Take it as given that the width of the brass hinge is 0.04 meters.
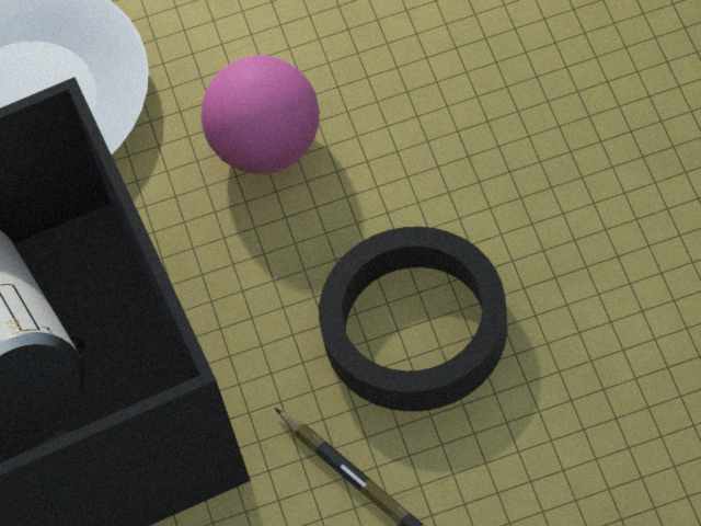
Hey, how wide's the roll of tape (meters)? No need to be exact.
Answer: 0.1 meters
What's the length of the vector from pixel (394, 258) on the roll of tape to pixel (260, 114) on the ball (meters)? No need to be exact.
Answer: 0.1 meters
